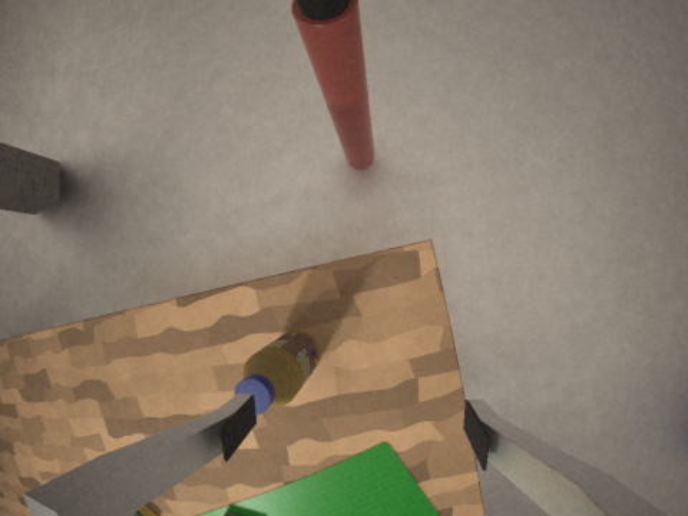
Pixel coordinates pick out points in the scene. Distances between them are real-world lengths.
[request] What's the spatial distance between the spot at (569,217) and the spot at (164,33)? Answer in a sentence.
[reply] Taking depth into account, the spot at (569,217) and the spot at (164,33) are 1741mm apart.
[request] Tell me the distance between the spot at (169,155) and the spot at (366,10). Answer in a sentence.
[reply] From the spot at (169,155) to the spot at (366,10) it is 891mm.
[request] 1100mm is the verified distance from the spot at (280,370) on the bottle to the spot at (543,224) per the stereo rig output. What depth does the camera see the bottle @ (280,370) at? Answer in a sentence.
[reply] Measured from the camera, the bottle @ (280,370) is 308mm away.
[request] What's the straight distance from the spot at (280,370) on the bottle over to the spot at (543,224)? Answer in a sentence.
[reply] The straight-line distance between the spot at (280,370) on the bottle and the spot at (543,224) is 1100mm.
